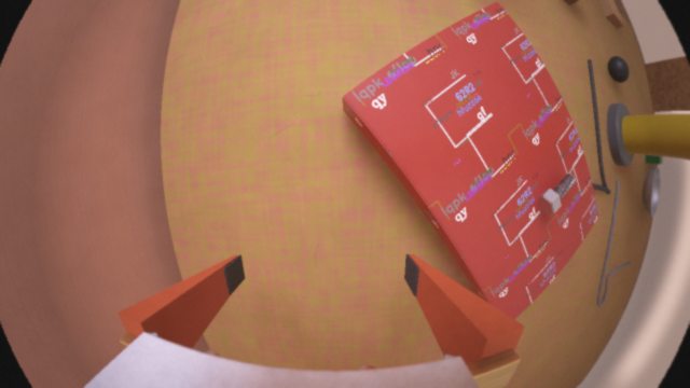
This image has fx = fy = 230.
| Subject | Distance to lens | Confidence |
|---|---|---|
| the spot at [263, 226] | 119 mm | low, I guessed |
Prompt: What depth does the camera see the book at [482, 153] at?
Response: 121 mm

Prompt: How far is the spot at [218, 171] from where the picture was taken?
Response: 158 mm

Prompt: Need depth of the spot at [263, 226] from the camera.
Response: 164 mm

